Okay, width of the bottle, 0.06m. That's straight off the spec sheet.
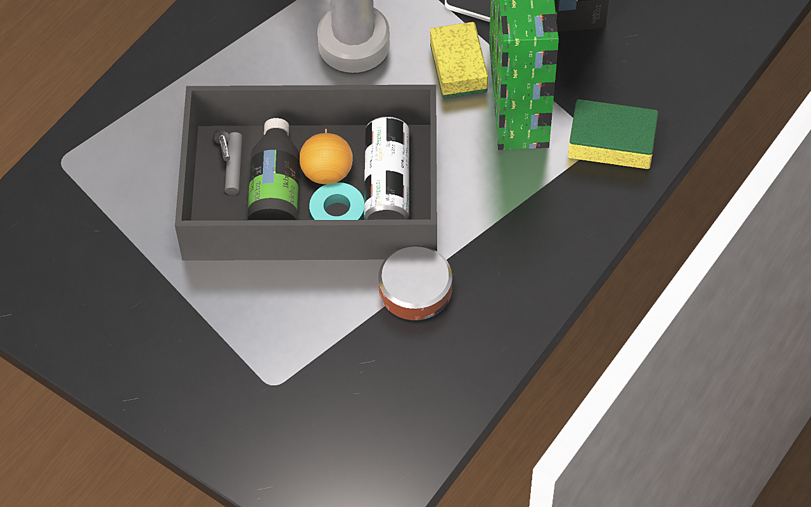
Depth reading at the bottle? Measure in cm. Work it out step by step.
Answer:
Real size = 6.0 cm, as given
Edge pixels: (250, 168), (298, 170)
Size in pixels = √((298 − 250)² + (170 − 168)²) = 48 px
Focal length ≈ 1890 px
Distance = focal length × real size ÷ size in pixels = 1890 × 6.0 ÷ 48 = 236.2 cm
